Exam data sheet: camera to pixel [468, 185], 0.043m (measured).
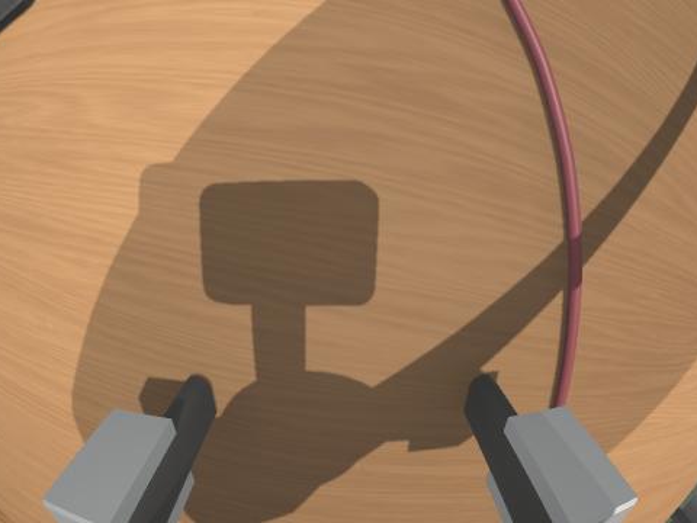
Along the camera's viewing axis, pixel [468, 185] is 0.043m out.
